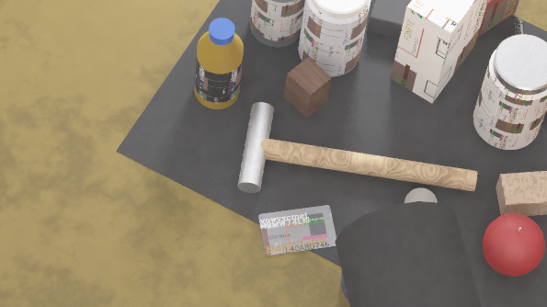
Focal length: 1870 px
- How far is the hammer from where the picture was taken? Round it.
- 2.2 m
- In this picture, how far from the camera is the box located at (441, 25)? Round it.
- 2.2 m
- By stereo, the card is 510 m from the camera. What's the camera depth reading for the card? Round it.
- 510 m can't be right. It looks like about 2.2 m.
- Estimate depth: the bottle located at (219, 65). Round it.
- 2.2 m
